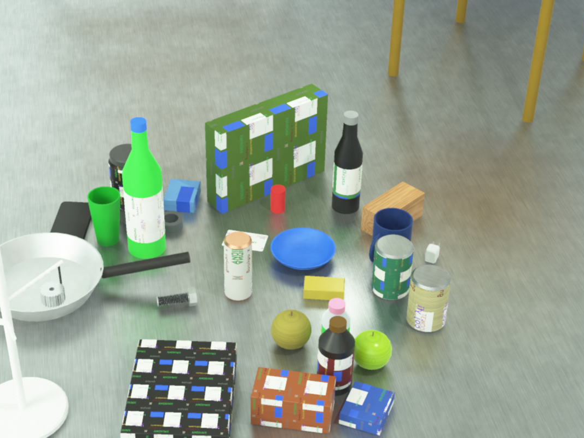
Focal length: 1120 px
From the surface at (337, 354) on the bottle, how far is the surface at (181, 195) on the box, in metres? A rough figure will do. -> The vector from the surface at (337, 354) on the bottle to the surface at (181, 195) on the box has a length of 0.6 m.
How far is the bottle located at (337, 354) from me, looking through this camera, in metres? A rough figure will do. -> Relative to the camera, the bottle located at (337, 354) sits at a depth of 1.9 m.
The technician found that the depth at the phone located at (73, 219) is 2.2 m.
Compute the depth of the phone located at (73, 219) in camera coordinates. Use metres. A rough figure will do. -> The z-distance from the camera to the phone located at (73, 219) is 2.2 m.
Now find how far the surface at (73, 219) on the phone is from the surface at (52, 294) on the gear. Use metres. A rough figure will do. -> A straight line from the surface at (52, 294) on the gear to the surface at (73, 219) on the phone would be 0.5 m long.
